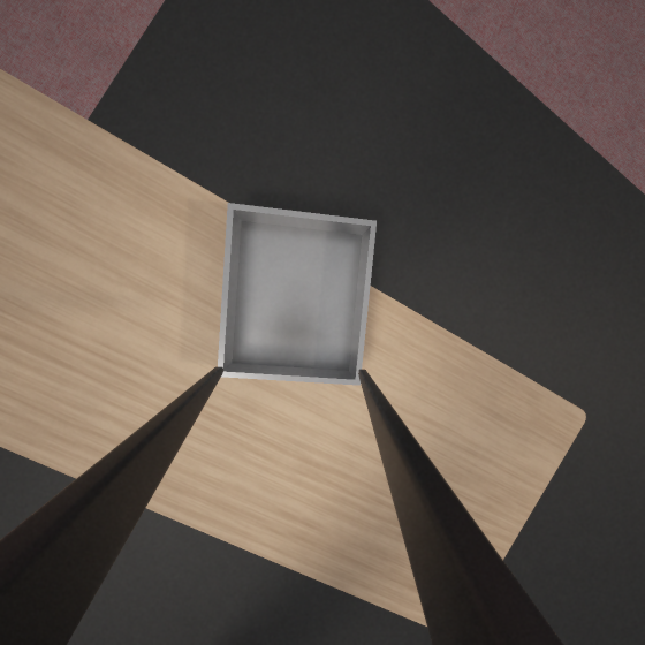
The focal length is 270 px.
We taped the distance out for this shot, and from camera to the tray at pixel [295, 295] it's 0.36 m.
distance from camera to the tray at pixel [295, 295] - 0.36 m
